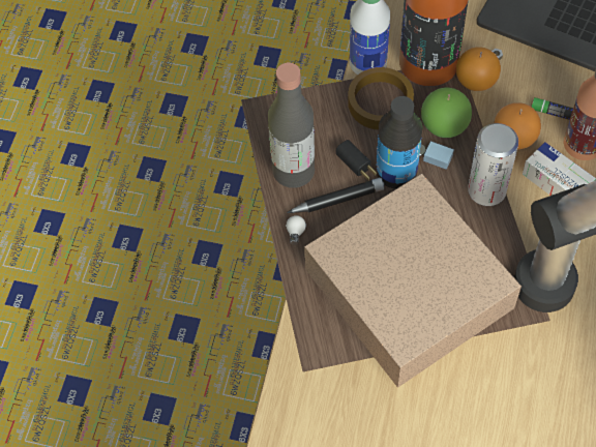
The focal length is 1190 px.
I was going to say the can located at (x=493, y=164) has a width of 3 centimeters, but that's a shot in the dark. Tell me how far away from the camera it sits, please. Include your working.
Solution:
Physical size ~ 5.1 cm
Endpoints: (473, 159), (511, 169)
Apparent size = sqrt((511 - 473)**2 + (169 - 159)**2) = 39 px
Distance from the camera = focal length * physical size / apparent size = 1190 * 5.1 / 39 = 155.6 cm
